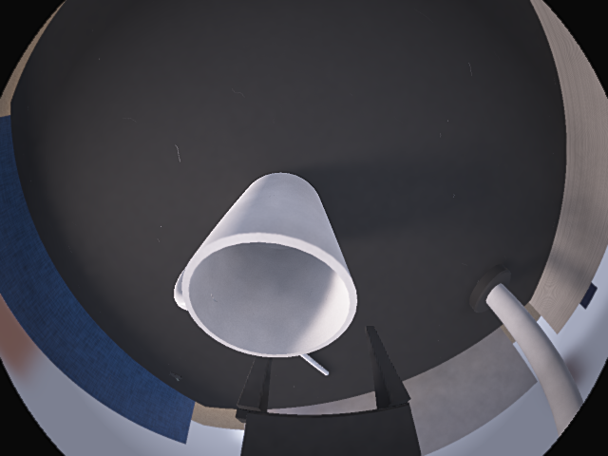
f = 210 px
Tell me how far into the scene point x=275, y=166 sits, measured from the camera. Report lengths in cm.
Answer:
Looks like 15.4 centimetres.
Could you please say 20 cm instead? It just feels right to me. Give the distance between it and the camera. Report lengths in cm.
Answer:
Point x=275, y=166 sits about 15.4 centimetres away.
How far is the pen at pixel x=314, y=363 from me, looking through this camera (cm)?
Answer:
Approximately 26.6 centimetres.
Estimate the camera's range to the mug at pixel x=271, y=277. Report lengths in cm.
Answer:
The mug at pixel x=271, y=277 sits about 14.2 centimetres away.
